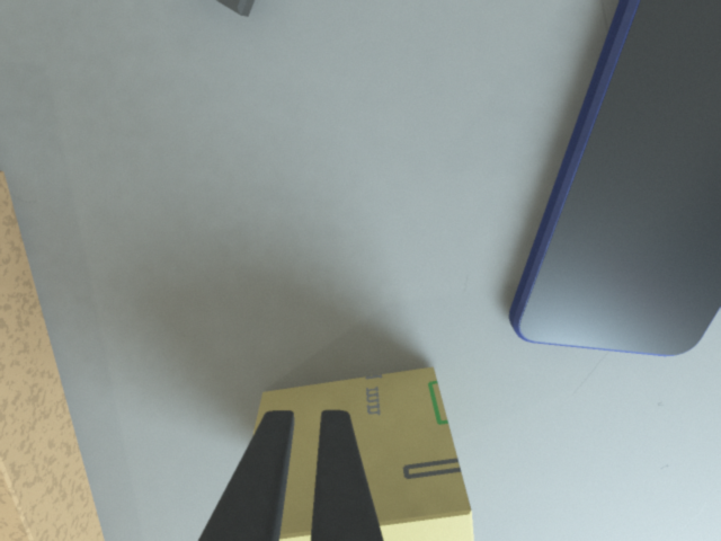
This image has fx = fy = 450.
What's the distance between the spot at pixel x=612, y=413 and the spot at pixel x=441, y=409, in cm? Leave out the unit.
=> 8.9
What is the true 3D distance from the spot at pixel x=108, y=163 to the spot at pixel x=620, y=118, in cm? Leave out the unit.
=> 15.2
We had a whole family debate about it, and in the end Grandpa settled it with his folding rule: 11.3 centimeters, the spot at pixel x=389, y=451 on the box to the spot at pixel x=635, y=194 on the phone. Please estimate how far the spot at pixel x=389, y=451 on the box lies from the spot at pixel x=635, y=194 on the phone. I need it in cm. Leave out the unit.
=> 11.3
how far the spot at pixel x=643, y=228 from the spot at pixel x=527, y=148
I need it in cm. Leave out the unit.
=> 4.7
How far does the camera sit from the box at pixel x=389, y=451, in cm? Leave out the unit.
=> 14.7
